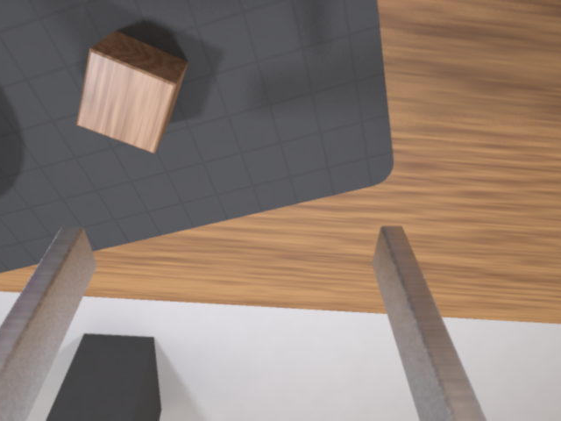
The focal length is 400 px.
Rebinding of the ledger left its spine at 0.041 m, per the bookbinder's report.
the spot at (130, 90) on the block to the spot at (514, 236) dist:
0.277 m
